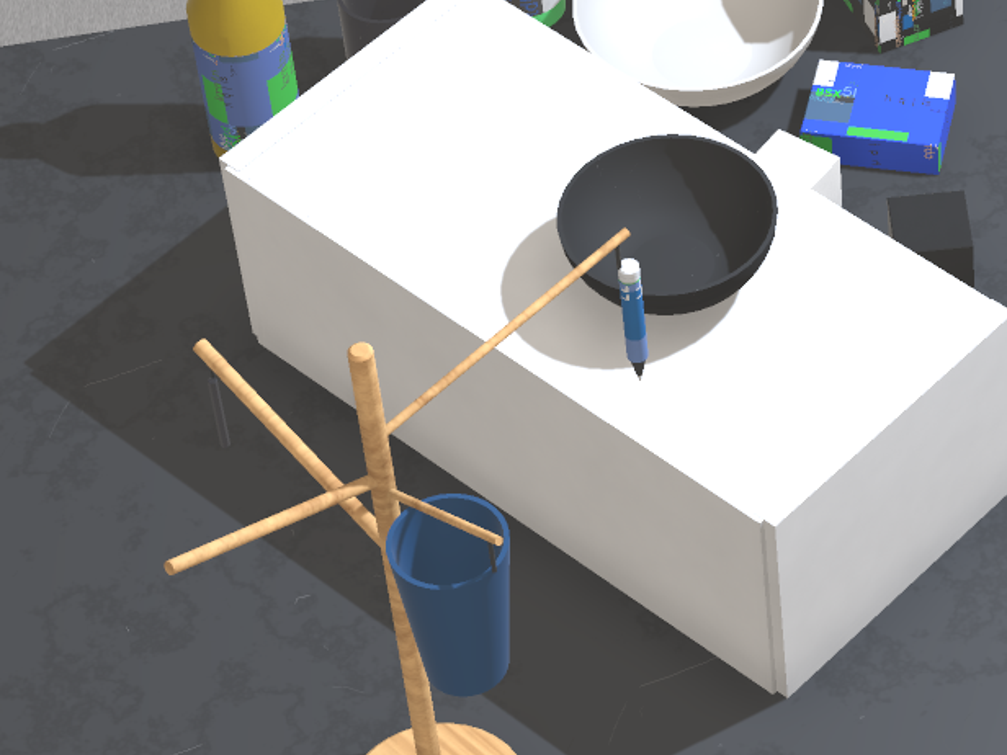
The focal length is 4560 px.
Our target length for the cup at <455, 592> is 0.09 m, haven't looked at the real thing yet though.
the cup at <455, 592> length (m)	0.11
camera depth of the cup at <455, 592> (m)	2.41
